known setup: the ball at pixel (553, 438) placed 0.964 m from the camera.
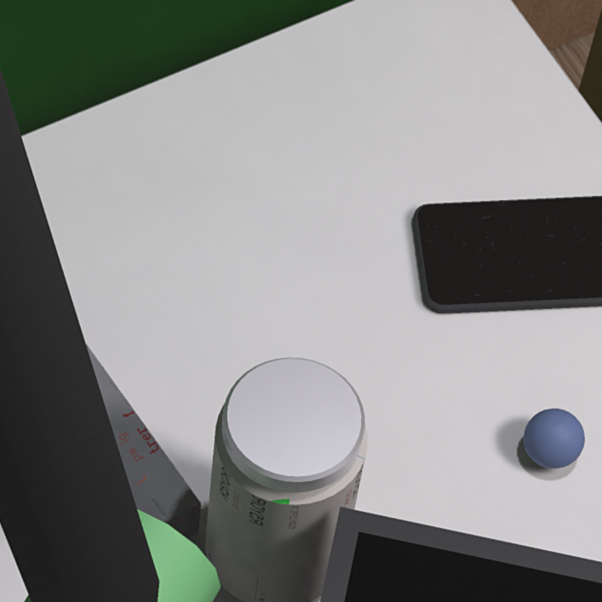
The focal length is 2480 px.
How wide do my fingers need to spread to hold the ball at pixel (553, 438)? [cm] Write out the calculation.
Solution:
Depth ≈ 96.4 cm (as stated)
Edges: (524, 438), (584, 438)
Apparent span = 584 − 524 = 60 px
Actual span = depth × apparent span ÷ focal length = 96.4 × 60 ÷ 2480 = 2.3 cm
